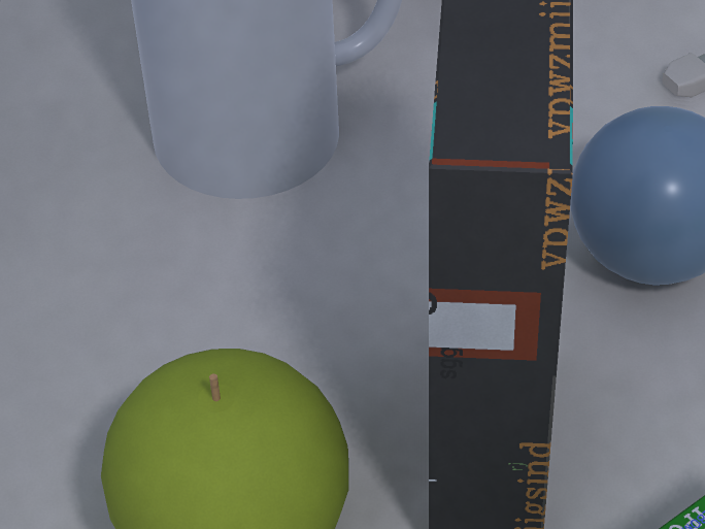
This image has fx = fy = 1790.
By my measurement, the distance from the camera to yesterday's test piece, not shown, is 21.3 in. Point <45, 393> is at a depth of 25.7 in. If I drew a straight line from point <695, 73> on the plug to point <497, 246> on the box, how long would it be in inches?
~11.5 in.
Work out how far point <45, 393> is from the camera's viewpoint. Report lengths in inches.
25.7 in.
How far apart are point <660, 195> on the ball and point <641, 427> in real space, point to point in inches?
~3.3 in.
